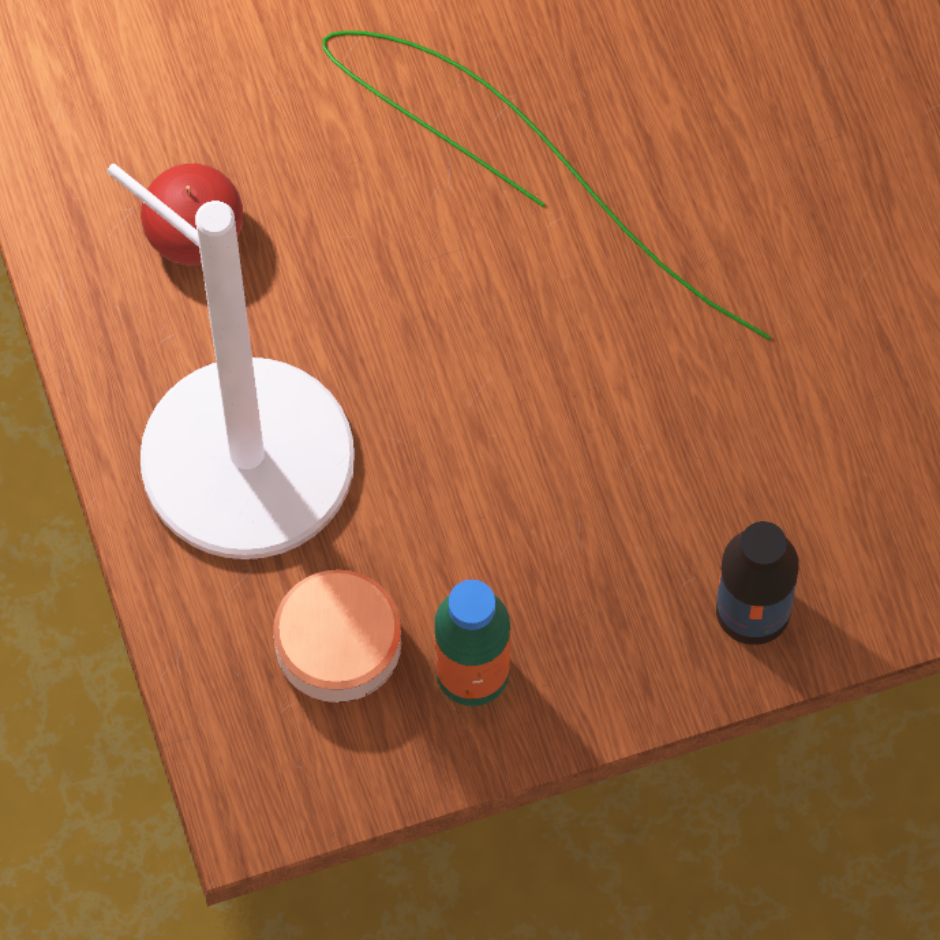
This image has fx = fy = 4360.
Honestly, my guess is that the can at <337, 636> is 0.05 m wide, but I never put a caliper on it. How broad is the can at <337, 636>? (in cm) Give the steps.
Distance ≈ 290.8 cm
Edge pixels: (274, 636), (400, 636)
Size in the image = 400 − 274 = 126 px
True size = distance × size in the image ÷ focal length = 290.8 × 126 ÷ 4360 = 8.4 cm
